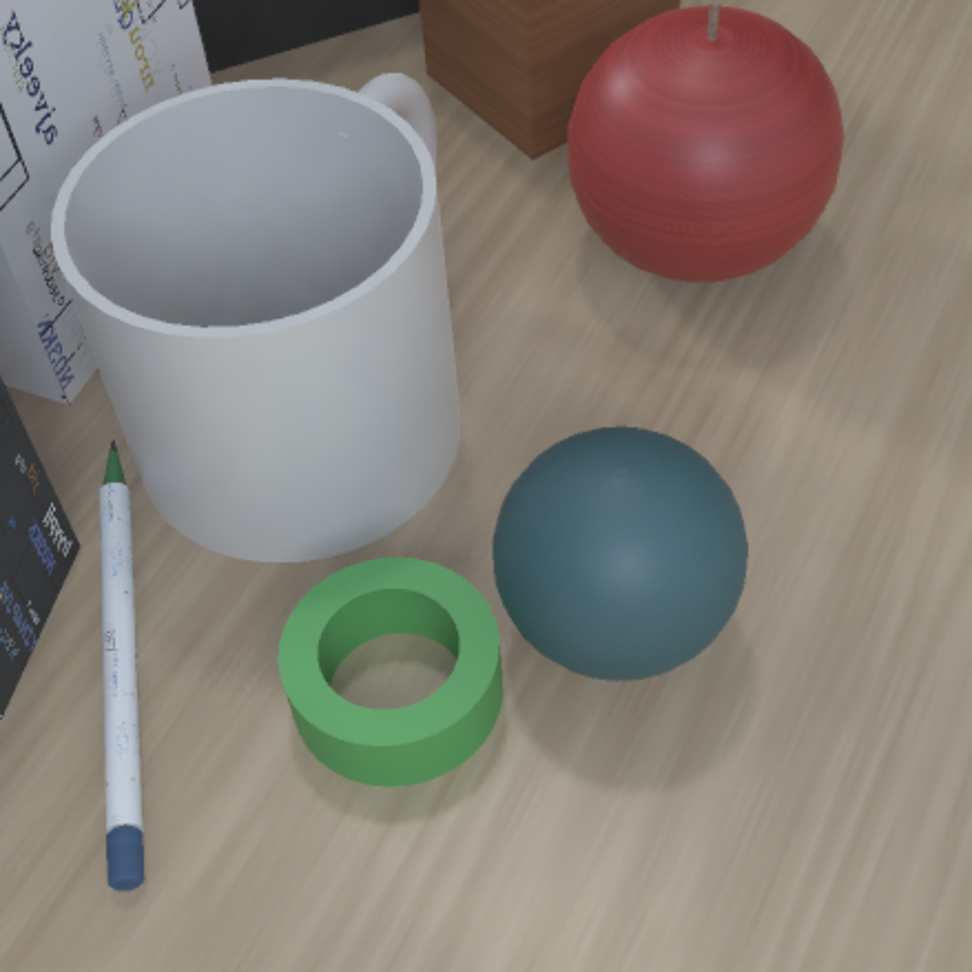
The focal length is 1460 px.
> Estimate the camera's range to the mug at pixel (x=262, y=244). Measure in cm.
39
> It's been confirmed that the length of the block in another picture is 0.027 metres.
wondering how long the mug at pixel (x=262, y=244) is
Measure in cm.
11.6
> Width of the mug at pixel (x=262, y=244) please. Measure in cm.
8.2
